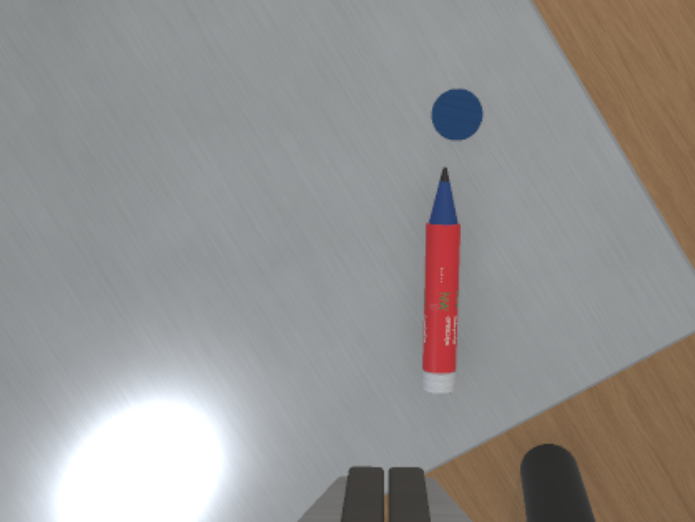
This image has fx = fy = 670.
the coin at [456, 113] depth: 32.7 cm.
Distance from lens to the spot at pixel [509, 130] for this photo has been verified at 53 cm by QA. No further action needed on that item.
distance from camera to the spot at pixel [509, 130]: 53 cm.
